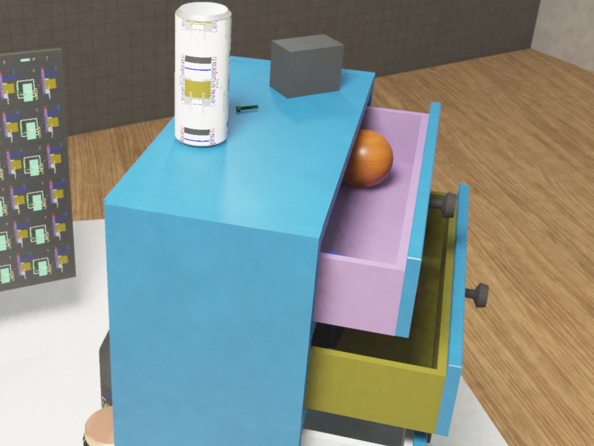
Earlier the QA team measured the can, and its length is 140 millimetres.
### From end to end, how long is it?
140 millimetres.

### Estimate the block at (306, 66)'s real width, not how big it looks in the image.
83 millimetres.

